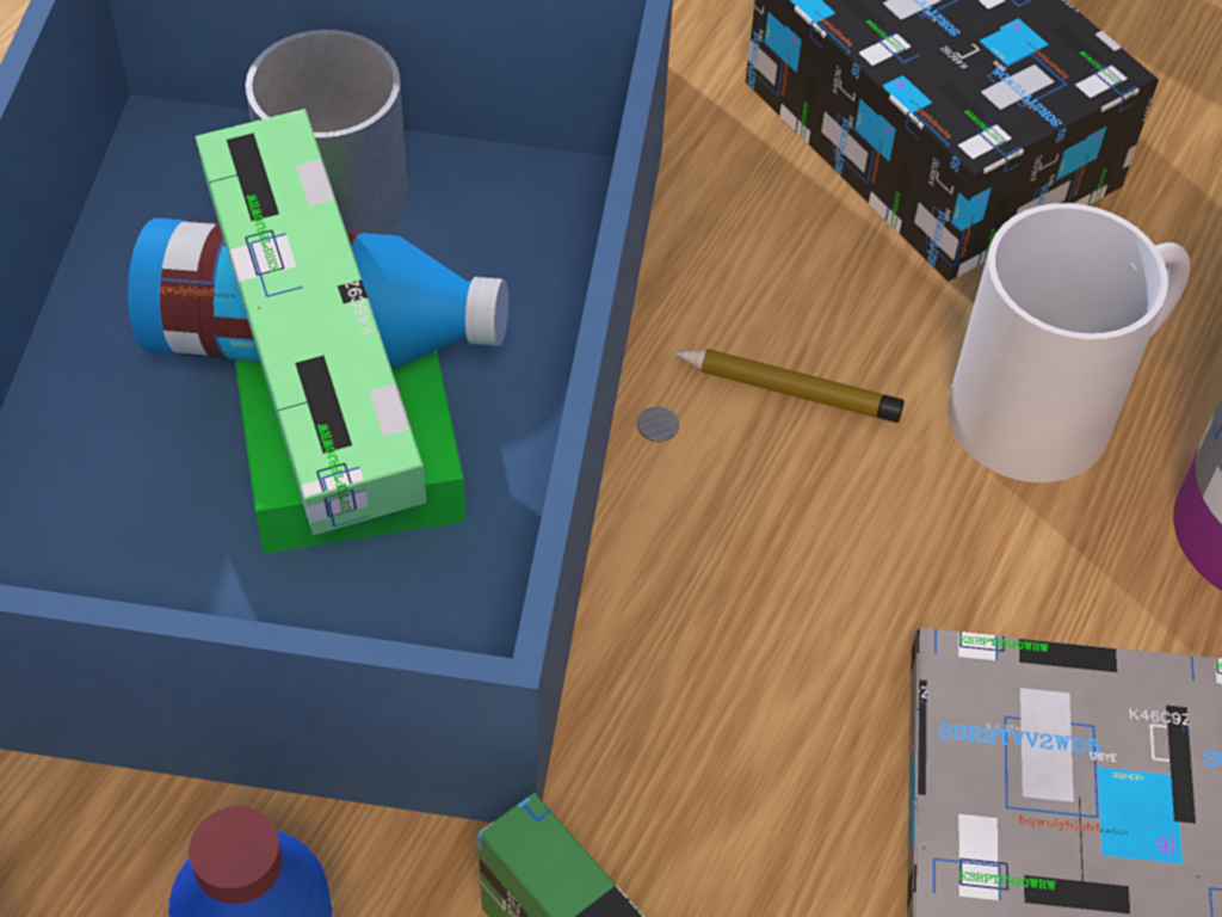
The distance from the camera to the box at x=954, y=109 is 992 mm.
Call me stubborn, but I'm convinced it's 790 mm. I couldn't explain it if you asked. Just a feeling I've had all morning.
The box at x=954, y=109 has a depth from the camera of 992 mm.
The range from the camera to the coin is 970 mm.
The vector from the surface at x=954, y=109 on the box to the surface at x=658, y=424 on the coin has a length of 215 mm.
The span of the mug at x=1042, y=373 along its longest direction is 132 mm.
